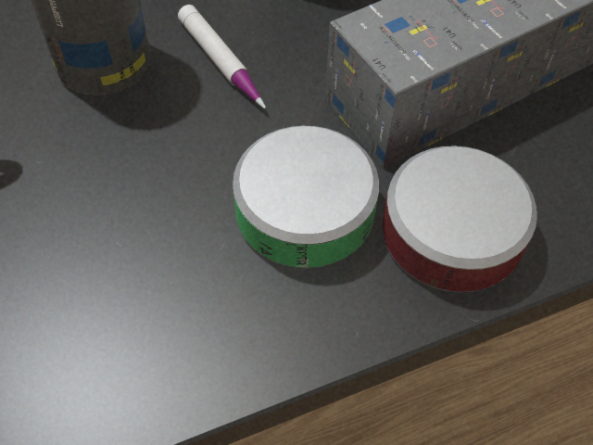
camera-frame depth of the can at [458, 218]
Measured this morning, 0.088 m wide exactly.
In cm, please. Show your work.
True span ≈ 8.8 cm (your figure)
Opposite edges: (388, 196), (528, 242)
Span in pixels = √((528 - 388)² + (242 - 196)²) = 147 px
Focal length ≈ 740 px
Depth = focal length · true span / span in pixels = 740 · 8.8 / 147 = 44.3 cm
